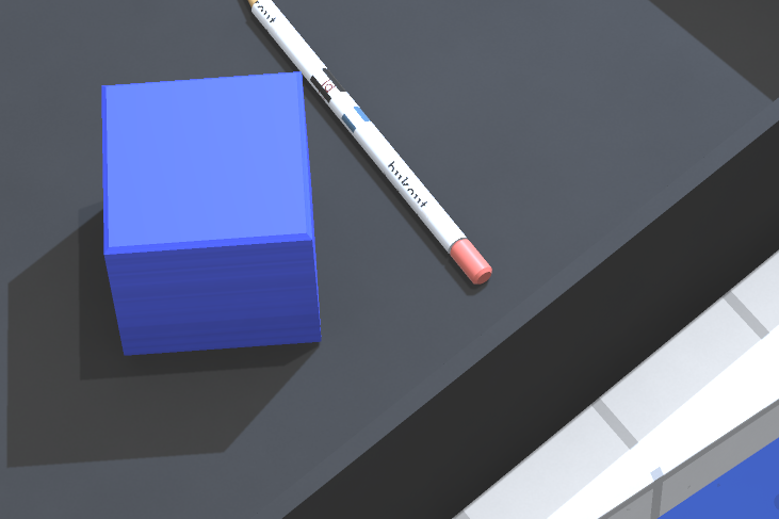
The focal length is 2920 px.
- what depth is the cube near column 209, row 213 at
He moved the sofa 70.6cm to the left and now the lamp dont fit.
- 80.6cm
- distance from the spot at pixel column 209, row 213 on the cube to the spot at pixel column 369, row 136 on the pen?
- 8.9cm
